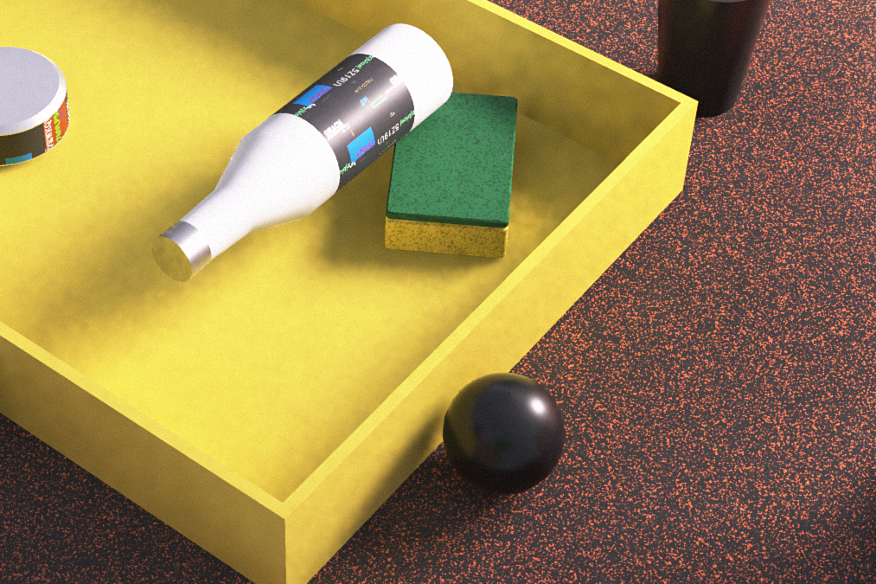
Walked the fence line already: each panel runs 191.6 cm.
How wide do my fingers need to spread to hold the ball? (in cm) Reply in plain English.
The span of the ball from edge to edge is 6.5 centimetres.
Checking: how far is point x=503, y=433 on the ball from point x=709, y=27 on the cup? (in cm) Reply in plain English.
A string stretched from point x=503, y=433 on the ball to point x=709, y=27 on the cup would measure 33.9 centimetres.
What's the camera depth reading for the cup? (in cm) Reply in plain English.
The cup is at a depth of 129.7 centimetres.
